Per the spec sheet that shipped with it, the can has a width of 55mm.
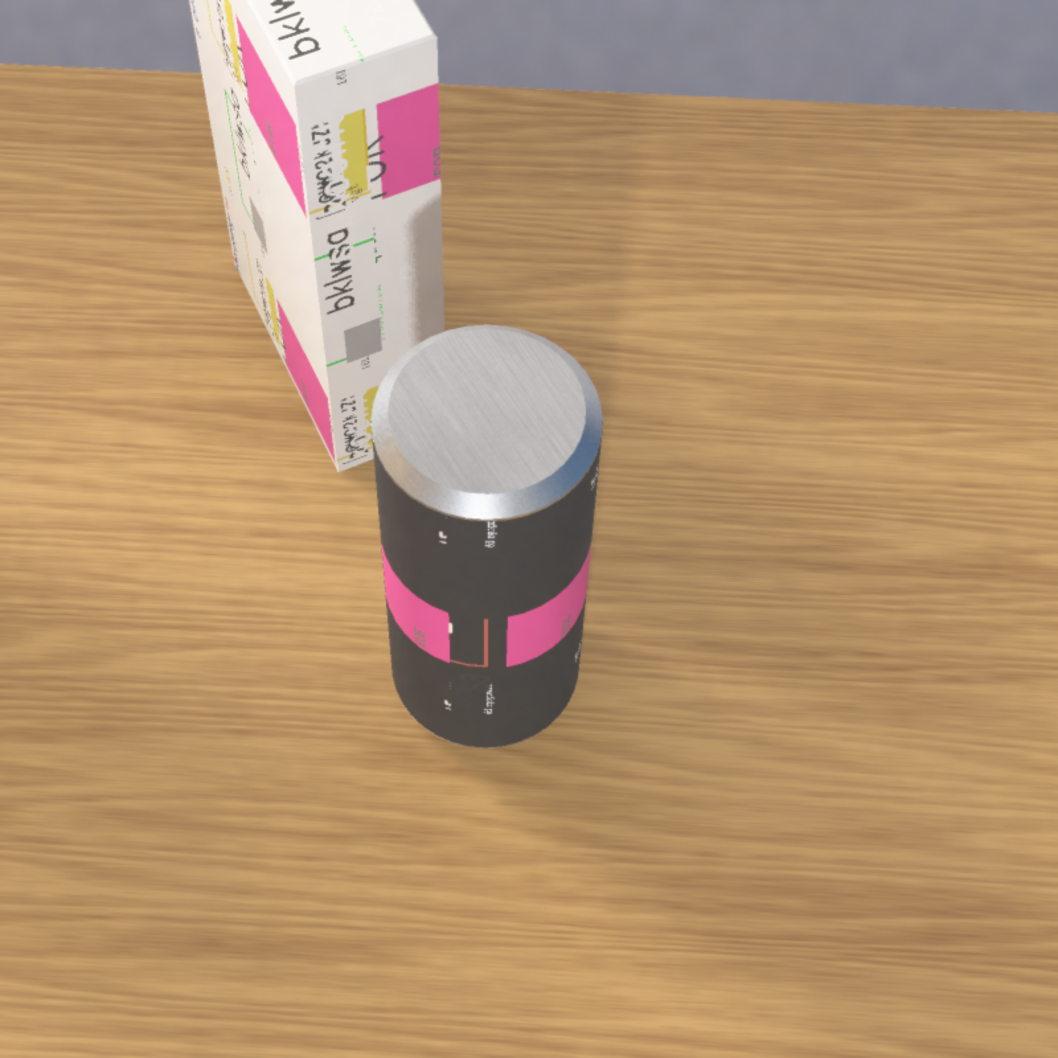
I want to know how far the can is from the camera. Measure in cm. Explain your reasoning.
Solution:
Physical size: about 5.5 cm, as given
Opposite edges: (381, 536), (591, 536)
Apparent size = 591 - 381 = 210 px
Focal length: about 2020 px
Distance = focal length * physical size / apparent size = 2020 * 5.5 / 210 = 52.9 cm
